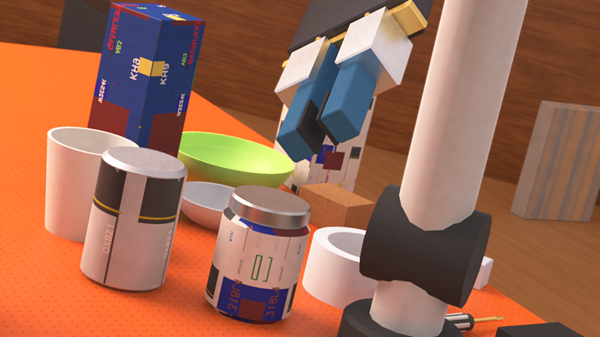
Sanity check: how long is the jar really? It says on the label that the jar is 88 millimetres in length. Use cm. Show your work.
Real size ≈ 8.8 cm (from the question)
No estimate is needed, so the answer is 8.8 cm.
